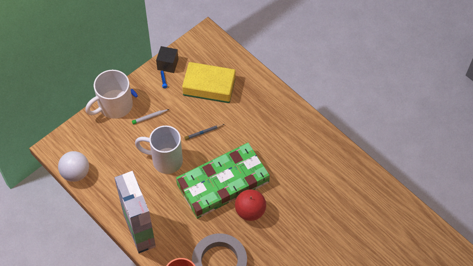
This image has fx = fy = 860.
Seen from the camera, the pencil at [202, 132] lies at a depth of 1.94 m.
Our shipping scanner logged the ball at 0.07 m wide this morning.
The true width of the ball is 0.07 m.
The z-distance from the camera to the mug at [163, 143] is 2.05 m.
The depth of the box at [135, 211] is 1.78 m.
